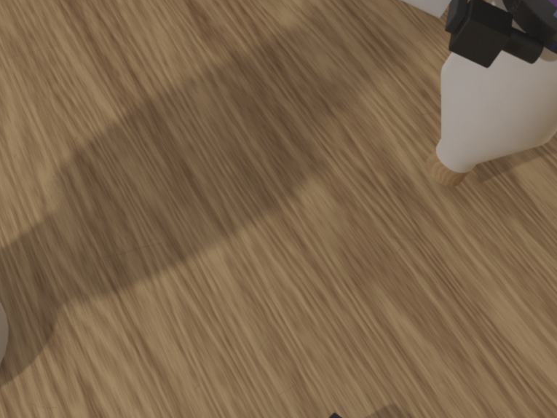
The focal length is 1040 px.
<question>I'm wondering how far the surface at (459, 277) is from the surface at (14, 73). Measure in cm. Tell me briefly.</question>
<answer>Just about 46.1 cm.</answer>
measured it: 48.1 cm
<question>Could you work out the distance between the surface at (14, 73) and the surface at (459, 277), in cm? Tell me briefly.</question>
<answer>I get 48.1 cm.</answer>
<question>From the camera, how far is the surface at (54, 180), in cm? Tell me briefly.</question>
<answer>The depth is 88.4 cm.</answer>
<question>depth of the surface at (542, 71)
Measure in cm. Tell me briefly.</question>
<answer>It's 66.6 cm away.</answer>
